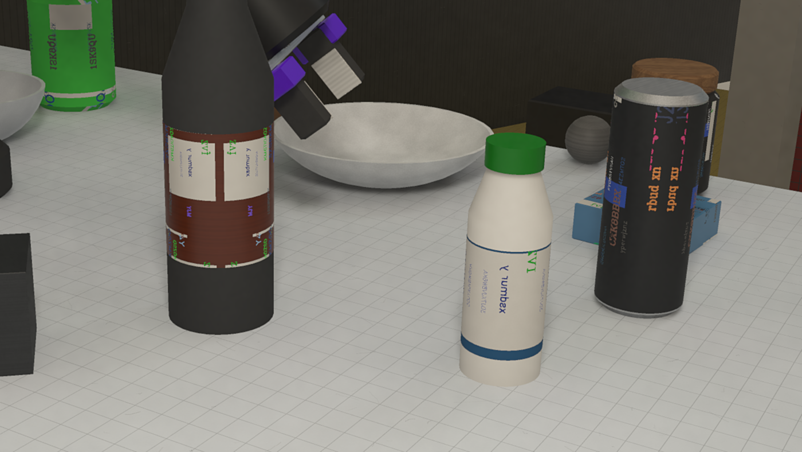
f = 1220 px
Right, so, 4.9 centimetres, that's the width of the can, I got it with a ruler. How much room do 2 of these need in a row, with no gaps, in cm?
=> 9.8 centimetres
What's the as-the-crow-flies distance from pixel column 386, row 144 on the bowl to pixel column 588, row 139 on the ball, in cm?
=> about 15.8 centimetres
